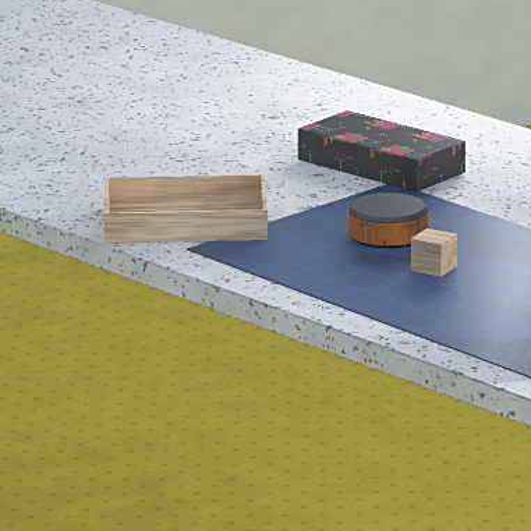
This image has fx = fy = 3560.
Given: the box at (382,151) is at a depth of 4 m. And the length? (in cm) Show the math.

Distance = 400.0 cm (your figure)
Edges: (297, 129), (464, 172)
Apparent size = sqrt((464 - 297)^2 + (172 - 129)^2) = 172 px
True size = distance * apparent size / focal length = 400.0 * 172 / 3560 = 19.3 cm
